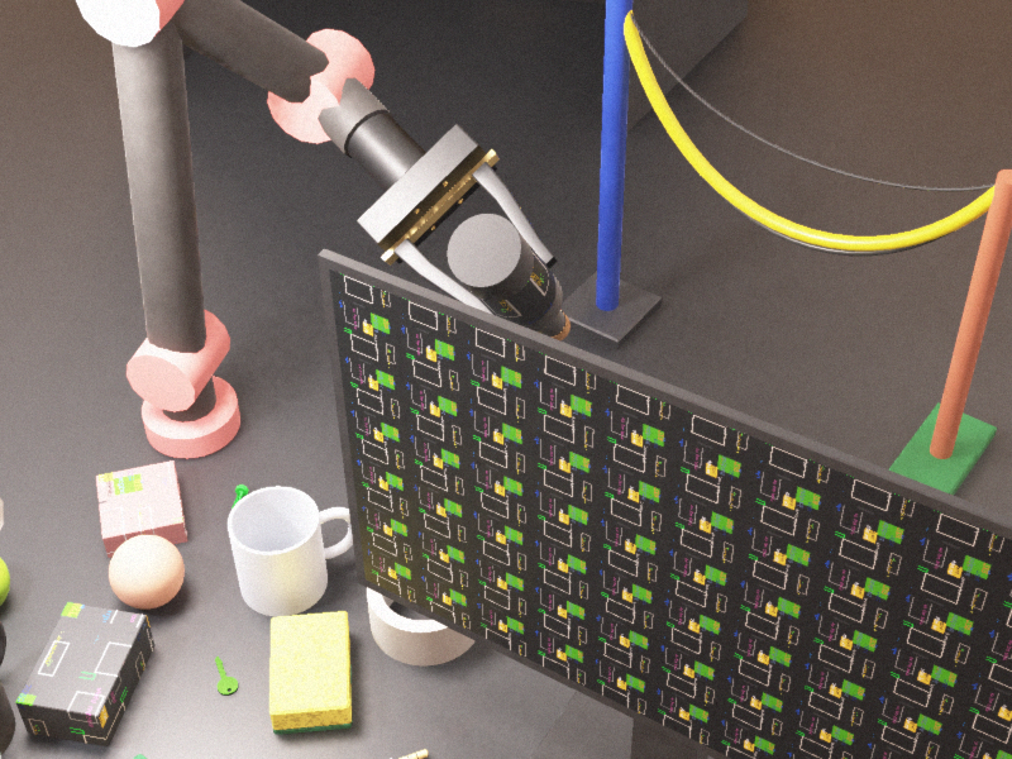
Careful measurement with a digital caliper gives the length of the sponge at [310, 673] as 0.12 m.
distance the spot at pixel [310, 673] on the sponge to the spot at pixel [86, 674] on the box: 0.22 m
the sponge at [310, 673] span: 0.12 m
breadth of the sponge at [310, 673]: 0.08 m
